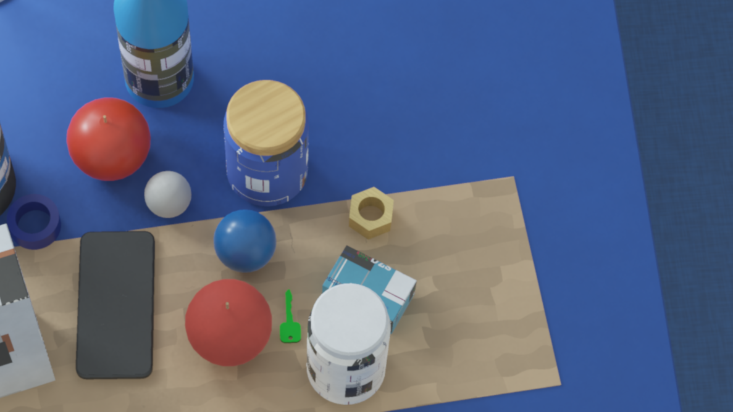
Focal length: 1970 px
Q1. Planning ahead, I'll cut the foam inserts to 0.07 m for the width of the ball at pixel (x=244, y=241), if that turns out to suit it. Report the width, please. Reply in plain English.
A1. Around 0.06 m across.

